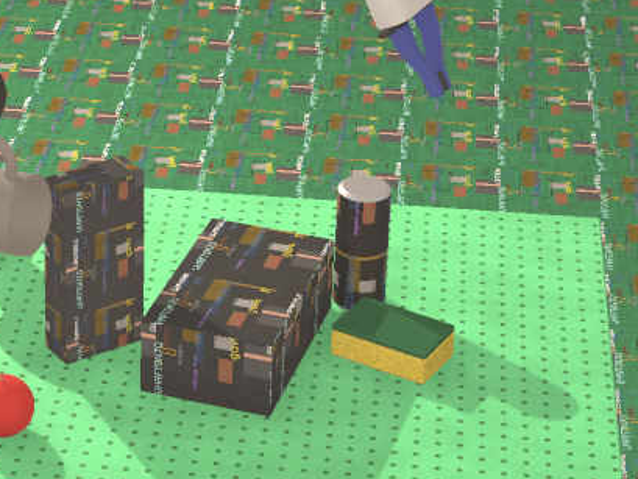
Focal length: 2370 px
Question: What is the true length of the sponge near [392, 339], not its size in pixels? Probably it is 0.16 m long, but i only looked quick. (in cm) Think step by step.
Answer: Distance from the camera ≈ 230.0 cm
Edge pixels: (337, 321), (448, 358)
Apparent size = √((448 - 337)² + (358 - 321)²) = 117 px
Physical size = distance from the camera · apparent size / focal length = 230.0 · 117 / 2370 = 11.4 cm
